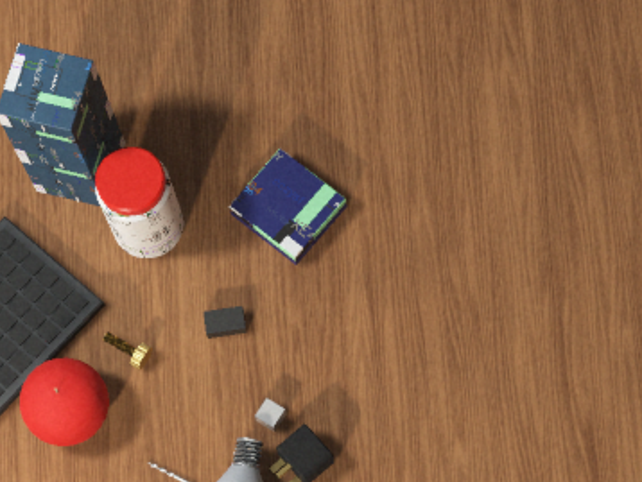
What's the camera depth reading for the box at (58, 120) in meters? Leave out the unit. 1.94
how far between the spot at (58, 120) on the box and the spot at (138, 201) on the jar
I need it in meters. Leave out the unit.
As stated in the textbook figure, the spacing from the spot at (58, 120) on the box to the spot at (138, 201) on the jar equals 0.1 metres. 0.1
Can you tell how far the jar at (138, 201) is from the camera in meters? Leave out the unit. 1.86
